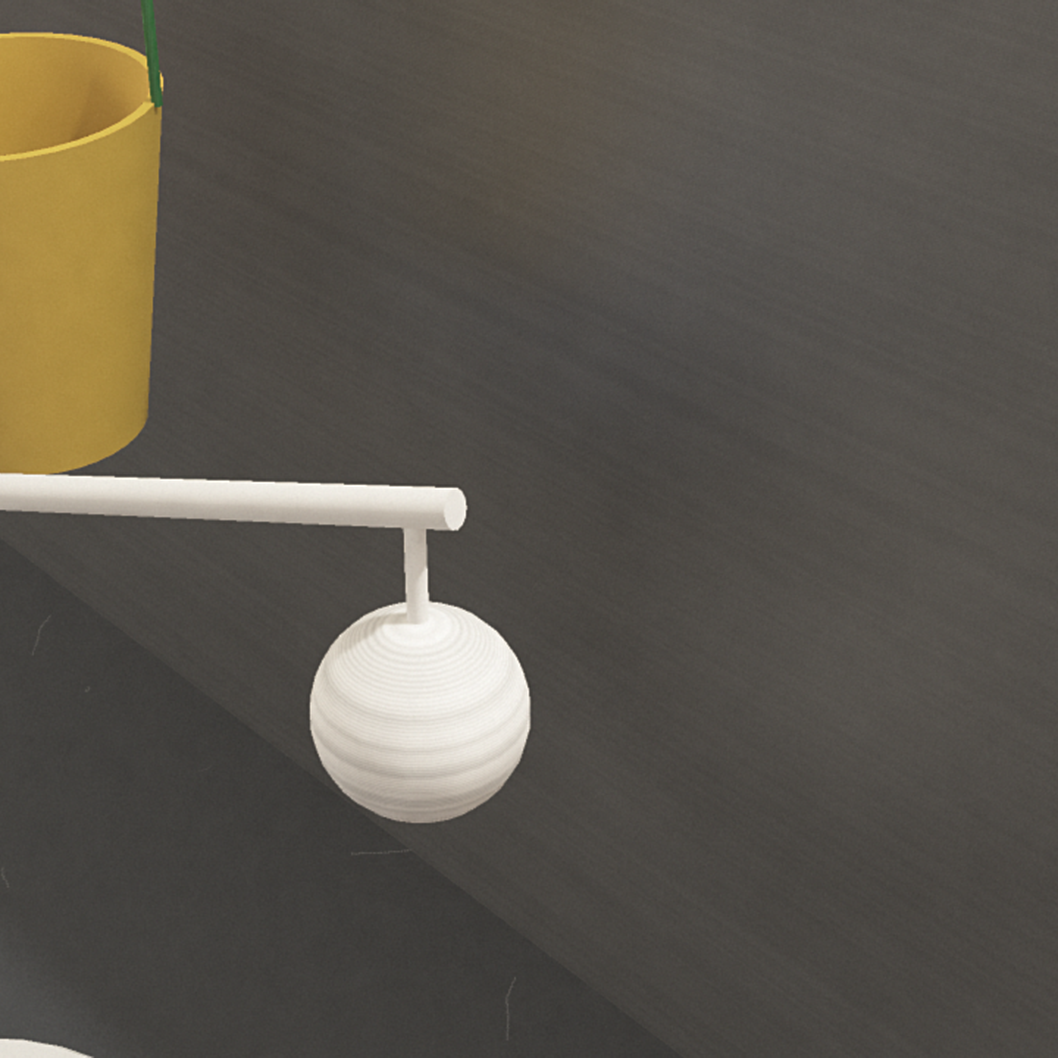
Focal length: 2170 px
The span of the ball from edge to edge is 1.5 inches.
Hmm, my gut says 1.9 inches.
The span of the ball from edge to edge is 1.5 inches.
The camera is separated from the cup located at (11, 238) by 20.8 inches.
